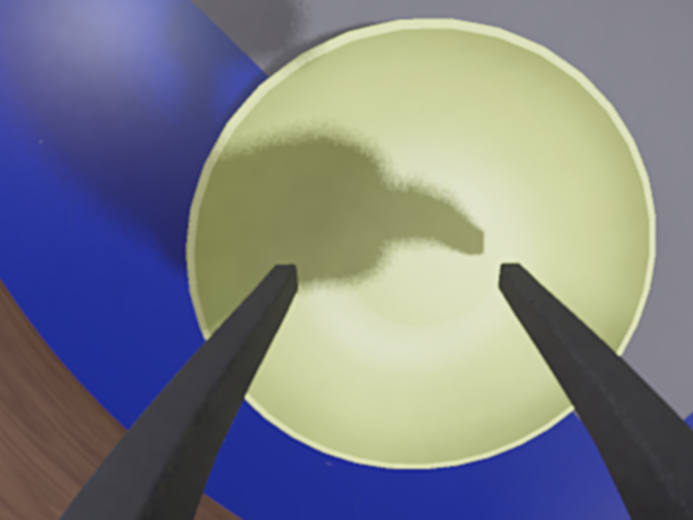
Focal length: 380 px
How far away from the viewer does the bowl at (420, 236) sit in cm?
Around 16.5 centimetres
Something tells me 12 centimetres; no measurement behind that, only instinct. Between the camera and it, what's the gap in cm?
Around 16.5 centimetres
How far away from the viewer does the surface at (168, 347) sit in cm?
Around 20.3 centimetres
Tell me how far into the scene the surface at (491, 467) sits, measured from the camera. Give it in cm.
Around 22 centimetres
